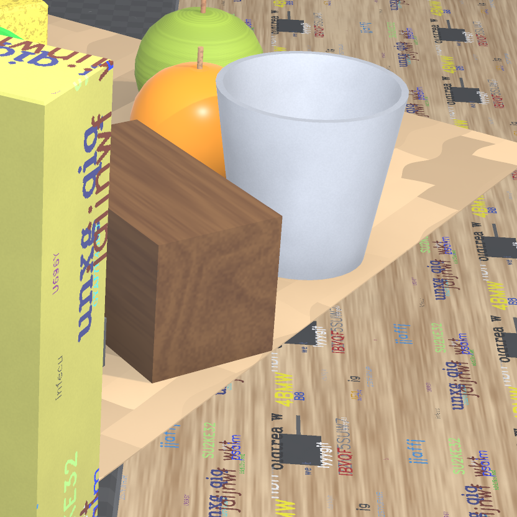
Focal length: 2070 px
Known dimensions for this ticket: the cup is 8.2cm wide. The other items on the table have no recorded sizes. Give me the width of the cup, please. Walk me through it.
Real size ≈ 8.2 cm, as given
So the width is 8.2 cm.
